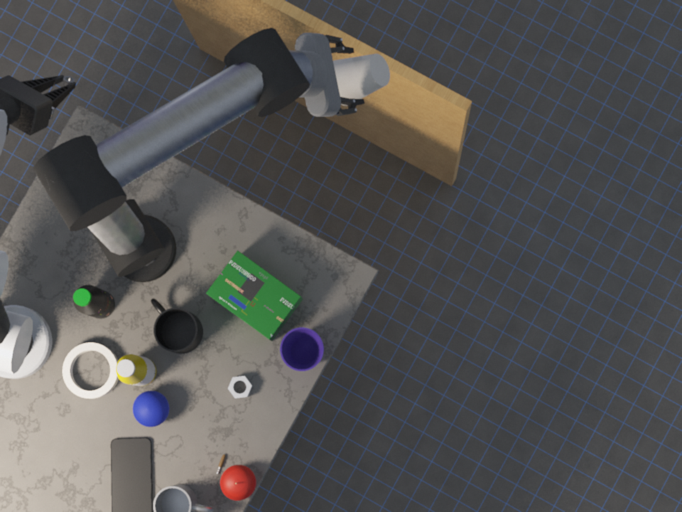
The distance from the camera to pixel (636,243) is 3.49 meters.
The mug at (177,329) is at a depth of 2.83 meters.
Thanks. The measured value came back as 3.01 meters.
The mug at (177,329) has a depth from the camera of 3.01 meters.
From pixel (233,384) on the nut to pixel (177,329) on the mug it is 0.16 meters.
